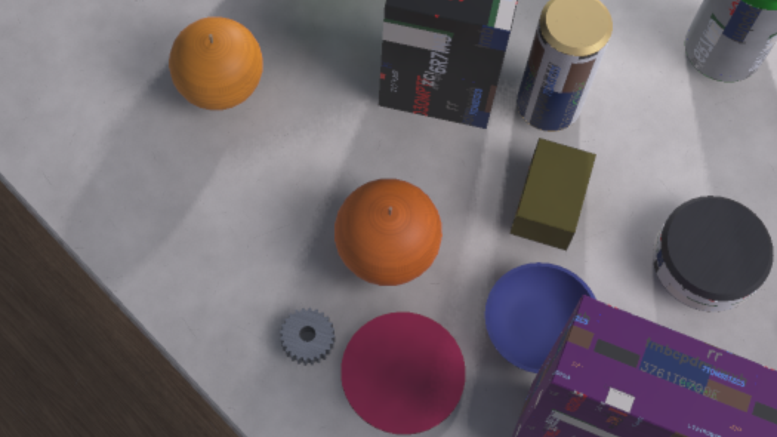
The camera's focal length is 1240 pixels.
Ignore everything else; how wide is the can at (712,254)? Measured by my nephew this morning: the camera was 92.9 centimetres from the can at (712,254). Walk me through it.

Distance from the camera ≈ 92.9 cm (from the question)
Endpoints: (671, 294), (753, 212)
Apparent size = √((753 − 671)² + (294 − 212)²) = 116 px
Actual size = distance from the camera × apparent size / focal length = 92.9 × 116 / 1240 = 8.7 cm
